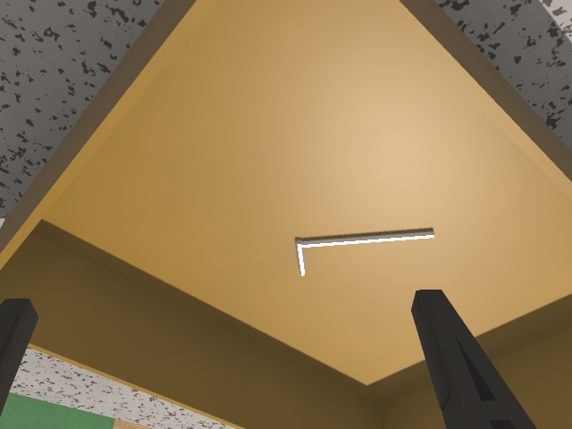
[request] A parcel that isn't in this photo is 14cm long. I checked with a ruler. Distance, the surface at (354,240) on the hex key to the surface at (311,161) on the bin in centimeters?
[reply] 6cm
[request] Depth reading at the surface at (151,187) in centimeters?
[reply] 25cm
